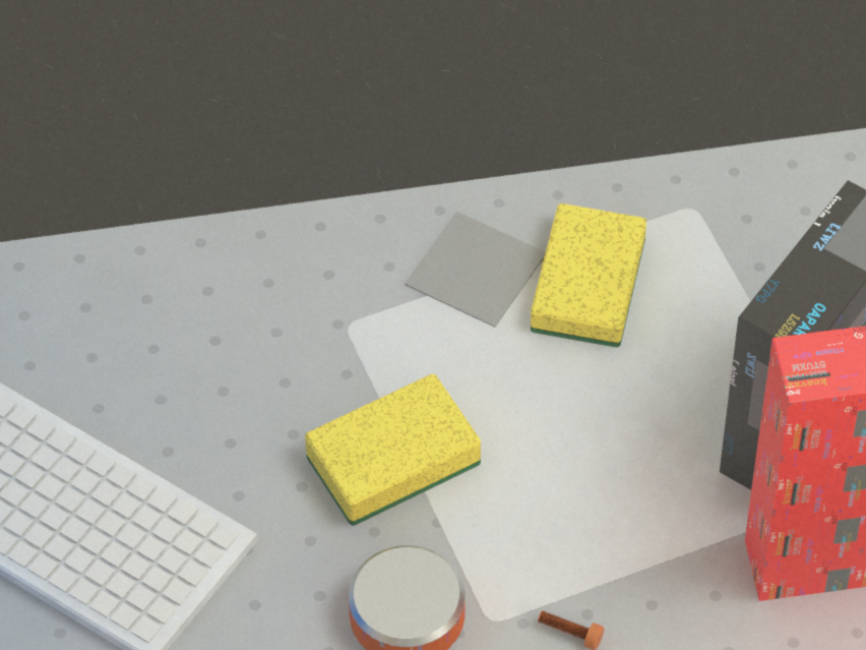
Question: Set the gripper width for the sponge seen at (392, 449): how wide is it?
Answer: Around 0.08 m across.

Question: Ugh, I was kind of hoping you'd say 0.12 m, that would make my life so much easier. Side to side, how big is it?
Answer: That'd be about 0.08 m.

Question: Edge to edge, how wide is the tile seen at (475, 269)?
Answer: I'd say 0.08 m.

